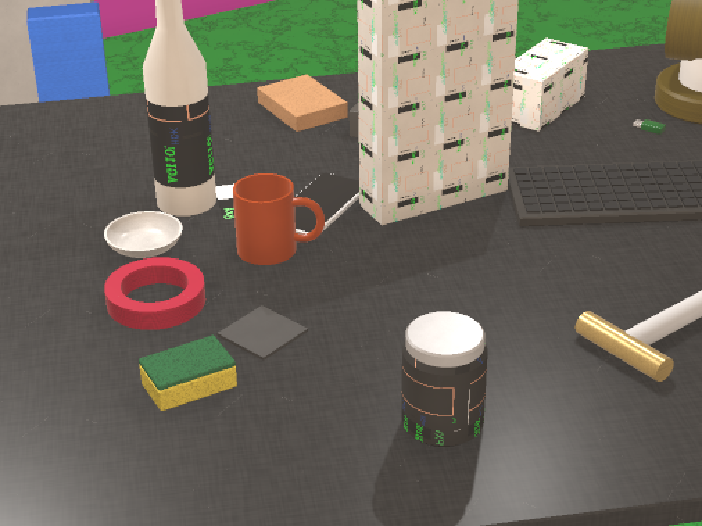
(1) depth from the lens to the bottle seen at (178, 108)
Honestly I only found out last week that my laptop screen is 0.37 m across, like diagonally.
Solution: About 1.59 m.
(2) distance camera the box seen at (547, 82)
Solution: About 1.82 m.
